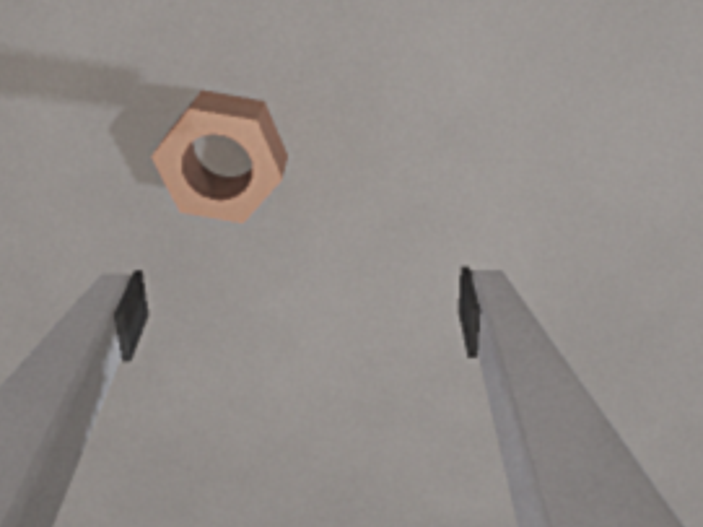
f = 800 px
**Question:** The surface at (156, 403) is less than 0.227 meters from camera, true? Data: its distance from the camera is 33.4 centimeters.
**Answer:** no

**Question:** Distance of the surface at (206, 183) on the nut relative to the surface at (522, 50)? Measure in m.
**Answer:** roughly 0.114 meters

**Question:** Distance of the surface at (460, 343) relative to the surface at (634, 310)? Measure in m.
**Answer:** roughly 0.066 meters

